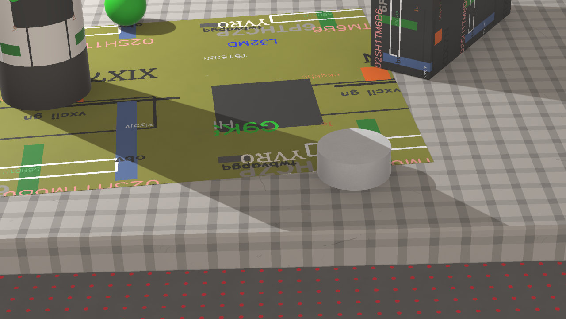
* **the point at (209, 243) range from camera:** 77cm.
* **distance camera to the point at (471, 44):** 103cm.
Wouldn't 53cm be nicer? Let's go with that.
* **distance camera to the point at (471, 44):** 103cm.
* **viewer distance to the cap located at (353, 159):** 81cm.
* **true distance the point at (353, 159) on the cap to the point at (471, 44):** 27cm.
